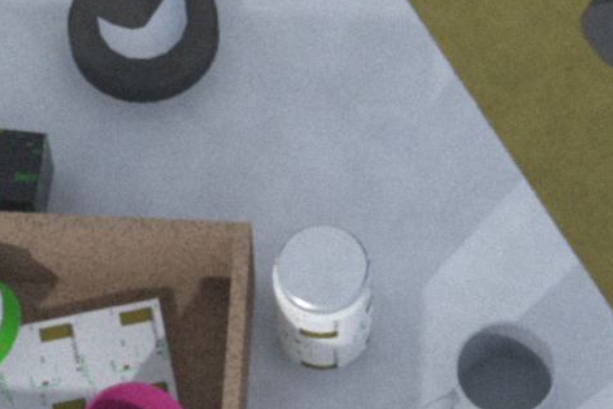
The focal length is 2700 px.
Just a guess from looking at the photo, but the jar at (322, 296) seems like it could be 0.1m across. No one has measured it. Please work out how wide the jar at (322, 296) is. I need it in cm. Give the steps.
Depth ≈ 216.0 cm
Edges: (274, 297), (372, 297)
Size in pixels = 372 − 274 = 98 px
Actual size = depth × size in pixels ÷ focal length = 216.0 × 98 ÷ 2700 = 7.8 cm
